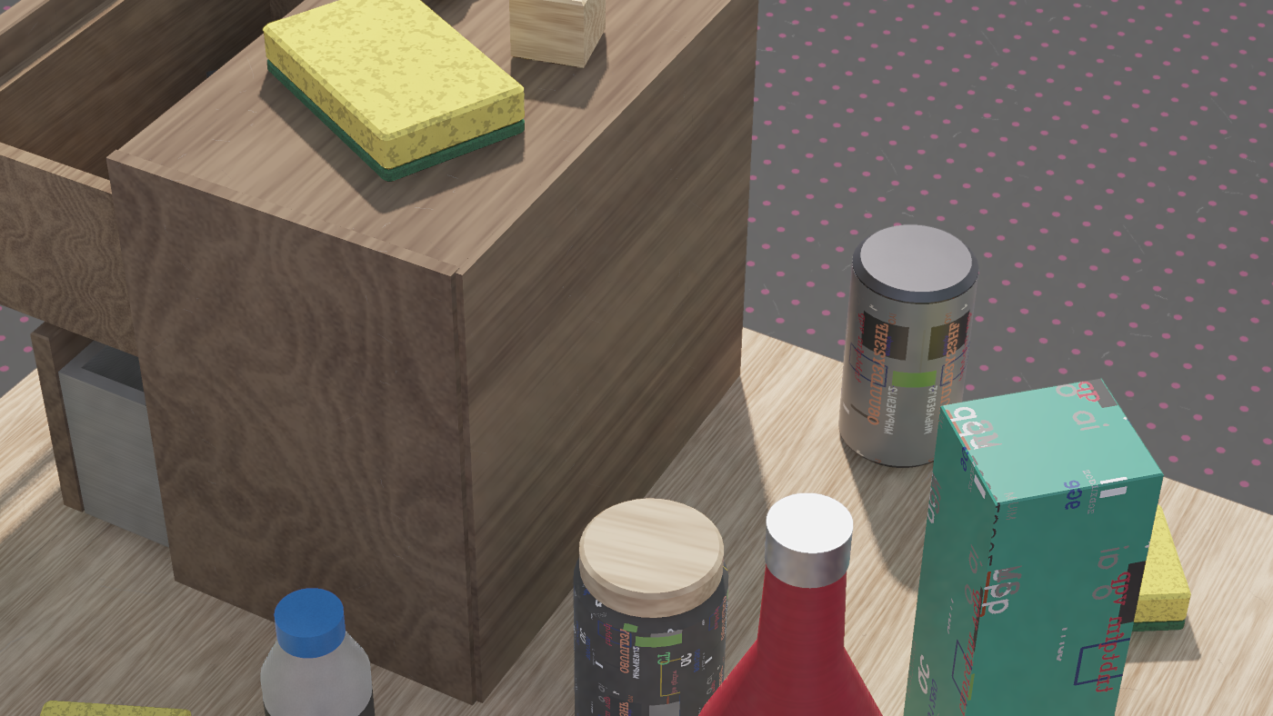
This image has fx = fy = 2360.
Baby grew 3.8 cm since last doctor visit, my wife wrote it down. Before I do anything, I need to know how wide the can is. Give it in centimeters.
6.5
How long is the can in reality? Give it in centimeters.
13.3
